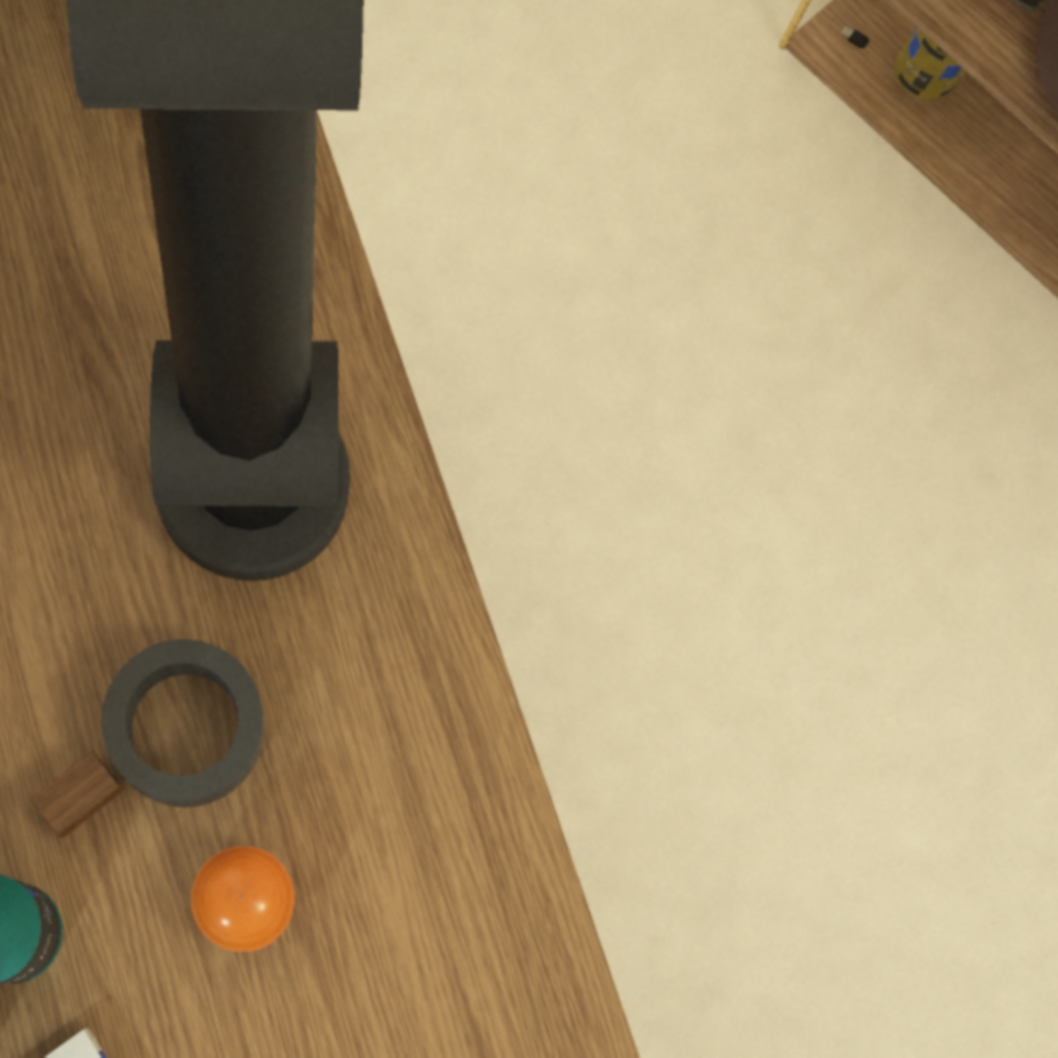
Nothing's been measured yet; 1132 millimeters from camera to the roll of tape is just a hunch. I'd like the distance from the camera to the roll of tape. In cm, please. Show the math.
Actual size ≈ 10.9 cm
Endpoints: (102, 723), (263, 723)
Apparent size = 263 − 102 = 161 px
Focal length ≈ 1750 px
Depth = focal length × actual size ÷ apparent size = 1750 × 10.9 ÷ 161 = 118.5 cm
